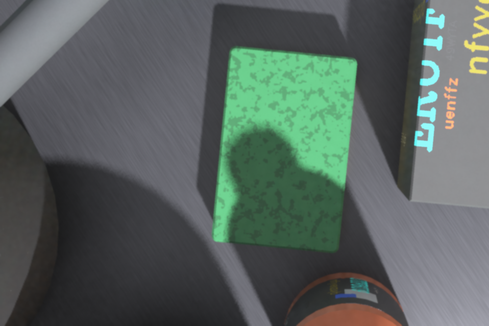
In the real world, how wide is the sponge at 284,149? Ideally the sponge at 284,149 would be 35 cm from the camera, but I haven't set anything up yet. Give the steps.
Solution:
Distance from the camera ≈ 45.9 cm
Opposite edges: (220, 143), (347, 155)
Size in the image = √((347 − 220)² + (155 − 143)²) = 128 px
Focal length ≈ 1010 px
Physical size = distance from the camera × size in the image ÷ focal length = 45.9 × 128 ÷ 1010 = 5.8 cm
